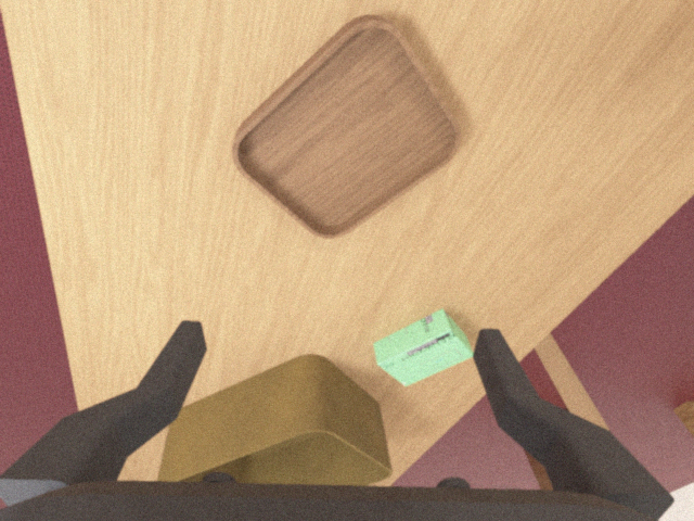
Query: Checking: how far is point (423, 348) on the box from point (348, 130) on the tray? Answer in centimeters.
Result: 25.1 centimetres
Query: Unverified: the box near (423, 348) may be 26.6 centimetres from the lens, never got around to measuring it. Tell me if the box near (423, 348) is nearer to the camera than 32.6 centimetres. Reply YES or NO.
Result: NO
